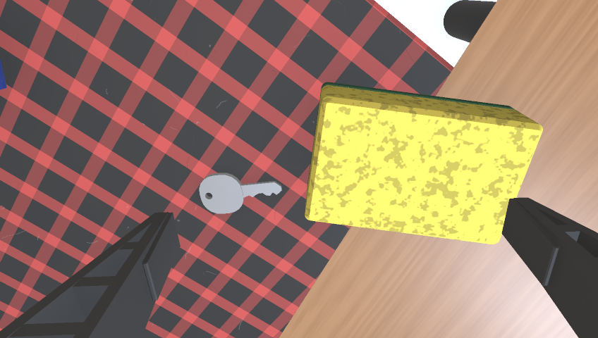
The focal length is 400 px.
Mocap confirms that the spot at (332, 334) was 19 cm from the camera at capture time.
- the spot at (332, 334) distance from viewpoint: 19 cm
